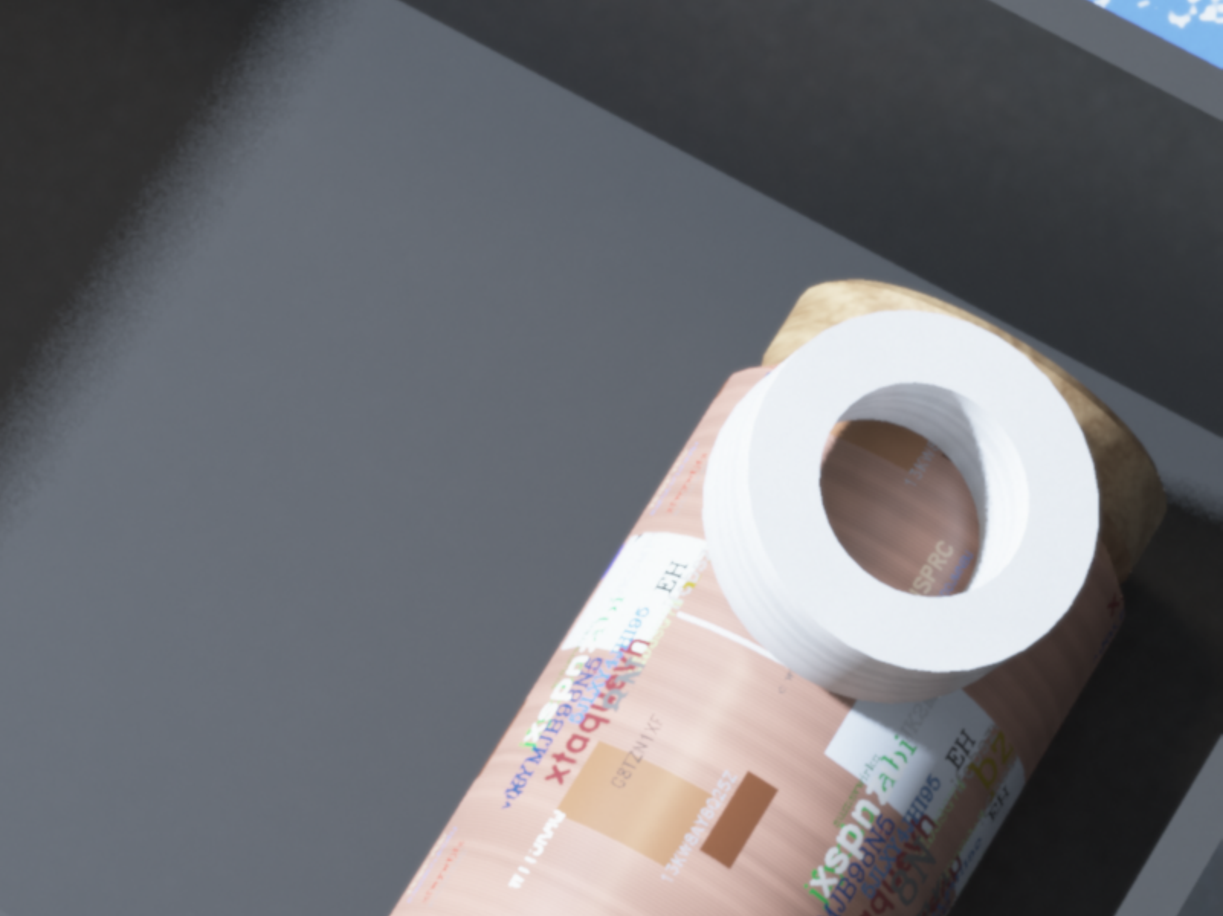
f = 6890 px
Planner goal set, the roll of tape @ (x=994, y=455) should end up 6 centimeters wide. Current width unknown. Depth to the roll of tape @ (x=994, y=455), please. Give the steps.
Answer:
True size ≈ 5.7 cm
Edges: (743, 624), (1055, 391)
Apparent size = √((1055 - 743)² + (624 - 391)²) = 389 px
Distance from the camera = focal length × true size / apparent size = 6890 × 5.7 / 389 = 101.0 cm
